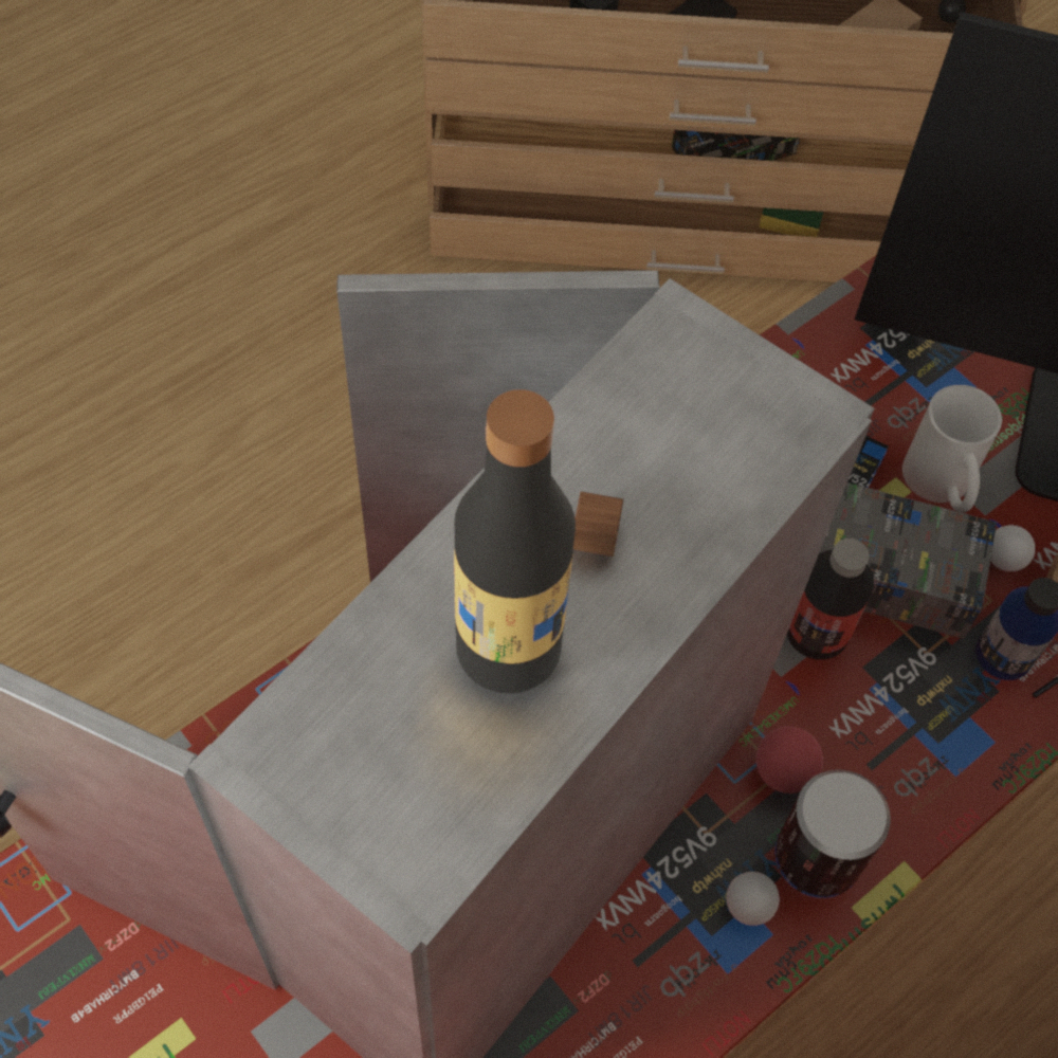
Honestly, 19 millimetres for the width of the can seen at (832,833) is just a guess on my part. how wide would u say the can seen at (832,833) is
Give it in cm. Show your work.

Distance ≈ 123.0 cm
Edge pixels: (792, 808), (869, 859)
Size in pixels = √((869 - 792)² + (859 - 808)²) = 92 px
Focal length ≈ 1570 px
Physical size = distance × size in pixels / focal length = 123.0 × 92 / 1570 = 7.2 cm
